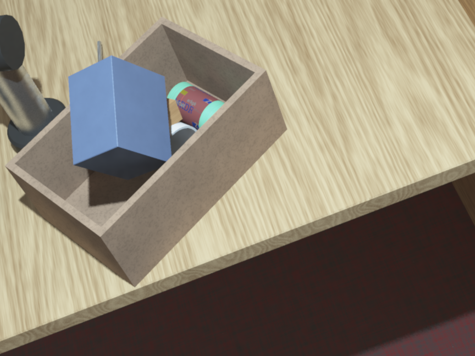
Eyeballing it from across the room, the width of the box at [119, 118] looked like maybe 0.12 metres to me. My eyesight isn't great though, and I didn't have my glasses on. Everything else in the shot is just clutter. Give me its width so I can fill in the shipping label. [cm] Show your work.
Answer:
Depth ≈ 126.8 cm
Edge pixels: (71, 120), (167, 115)
Apparent size = √((167 − 71)² + (120 − 115)²) = 96 px
Focal length ≈ 1010 px
Physical size = depth × apparent size ÷ focal length = 126.8 × 96 ÷ 1010 = 12.1 cm
